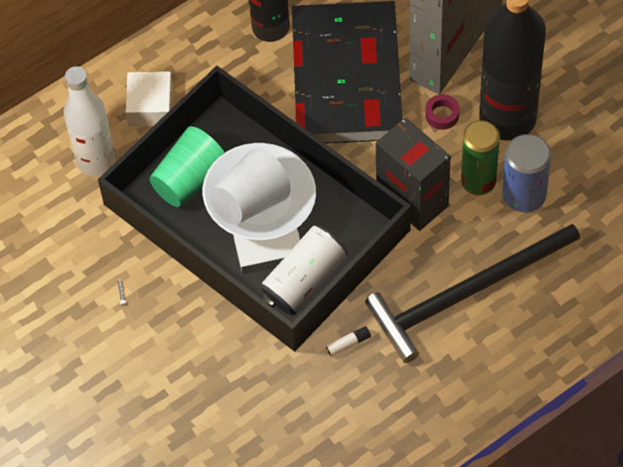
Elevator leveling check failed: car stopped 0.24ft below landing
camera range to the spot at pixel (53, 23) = 11.6ft
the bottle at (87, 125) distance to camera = 10.2ft
